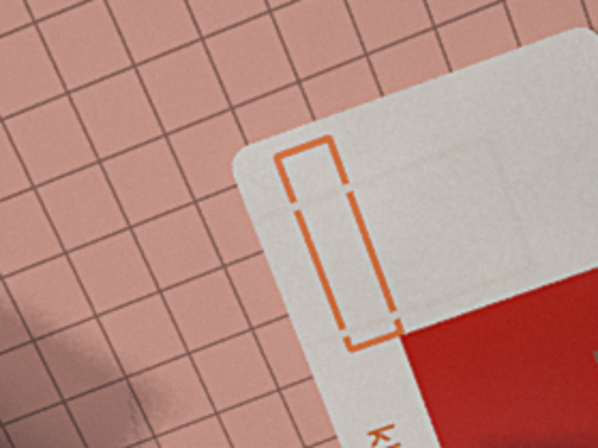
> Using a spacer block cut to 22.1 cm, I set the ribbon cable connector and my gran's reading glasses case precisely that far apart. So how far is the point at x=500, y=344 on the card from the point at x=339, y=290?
That's roughly 2.5 cm.
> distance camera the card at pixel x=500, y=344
It's 13.5 cm away.
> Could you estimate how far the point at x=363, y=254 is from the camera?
Estimated at 13.5 cm.
